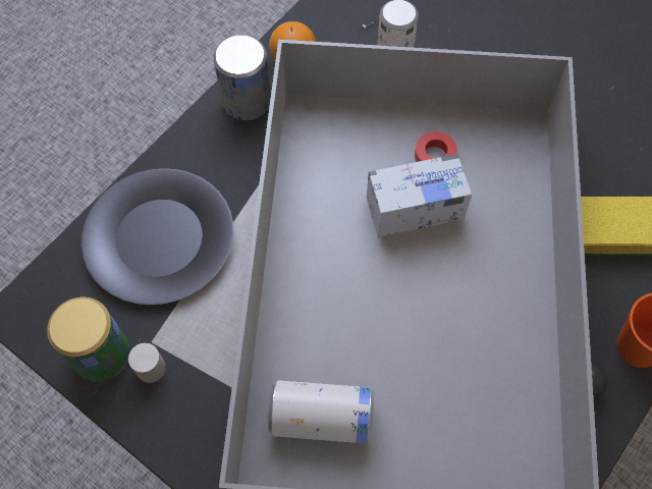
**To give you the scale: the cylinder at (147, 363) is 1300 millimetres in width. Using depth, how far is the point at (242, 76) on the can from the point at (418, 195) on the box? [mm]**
288 millimetres

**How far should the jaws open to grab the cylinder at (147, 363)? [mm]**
It looks closer to 35 millimetres, so I'd double-check that 1300 millimetres.

